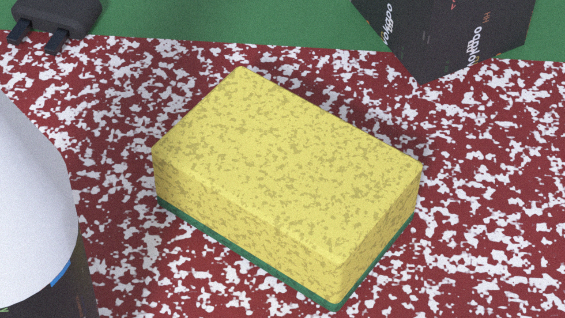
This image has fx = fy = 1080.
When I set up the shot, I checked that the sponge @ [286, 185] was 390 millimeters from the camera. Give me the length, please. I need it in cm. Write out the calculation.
Distance from the camera = 39.0 cm (your figure)
Edge pixels: (183, 117), (390, 246)
Size in pixels = √((390 - 183)² + (246 - 117)²) = 244 px
Physical size = distance from the camera · size in pixels / focal length = 39.0 · 244 / 1080 = 8.8 cm
